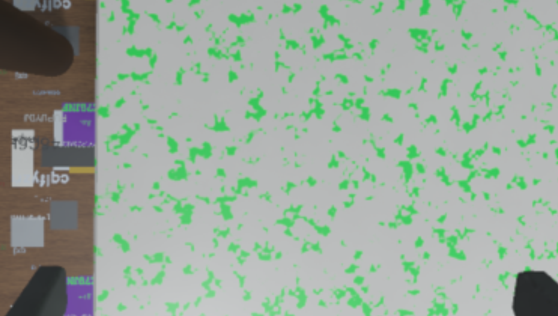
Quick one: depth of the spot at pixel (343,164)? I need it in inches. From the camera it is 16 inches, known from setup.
16
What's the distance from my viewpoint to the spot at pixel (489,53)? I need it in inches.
16.5
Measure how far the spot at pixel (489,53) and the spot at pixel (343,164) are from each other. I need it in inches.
5.1
